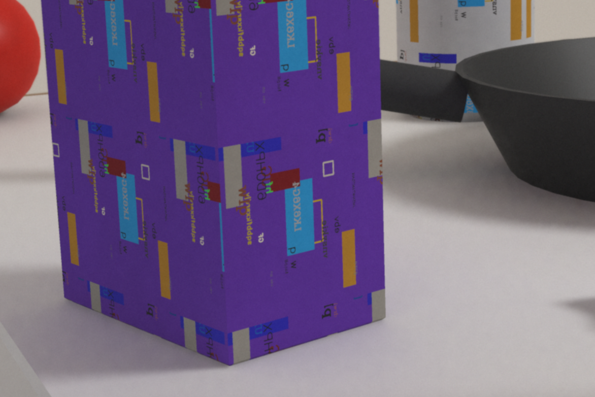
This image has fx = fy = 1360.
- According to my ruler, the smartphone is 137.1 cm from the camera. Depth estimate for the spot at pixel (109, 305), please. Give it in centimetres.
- Approx. 41.5 cm.
